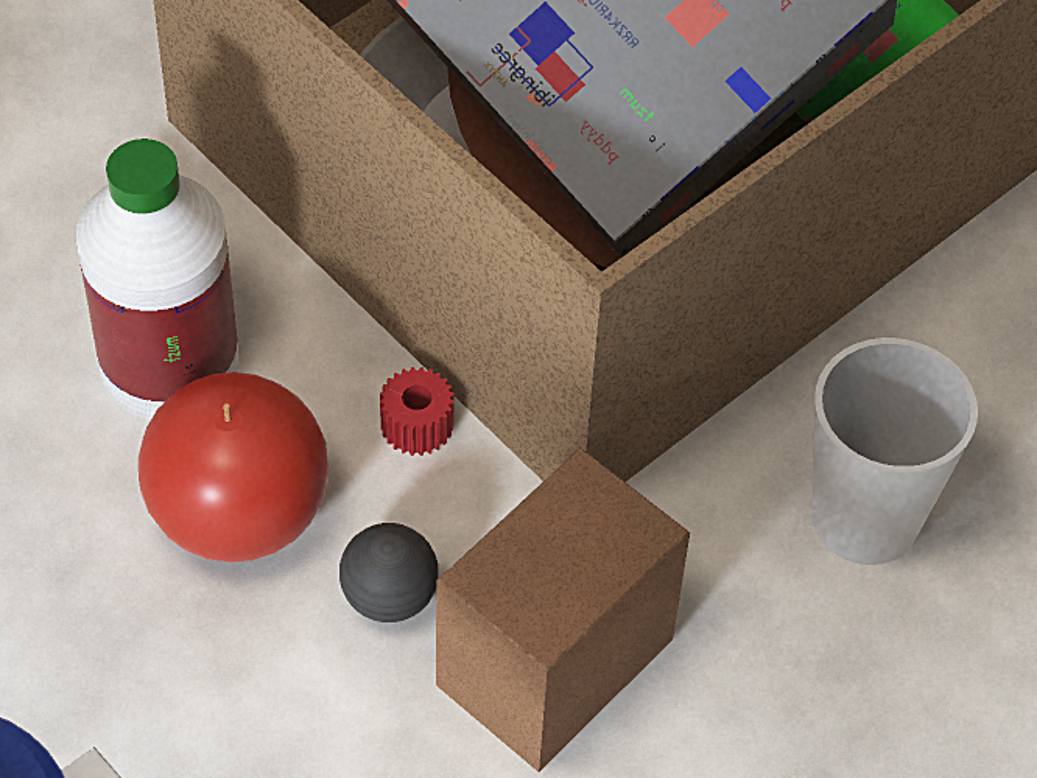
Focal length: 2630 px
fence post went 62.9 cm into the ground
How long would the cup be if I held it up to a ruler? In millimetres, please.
approx. 100 millimetres
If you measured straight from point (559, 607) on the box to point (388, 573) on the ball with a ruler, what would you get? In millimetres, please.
approx. 97 millimetres
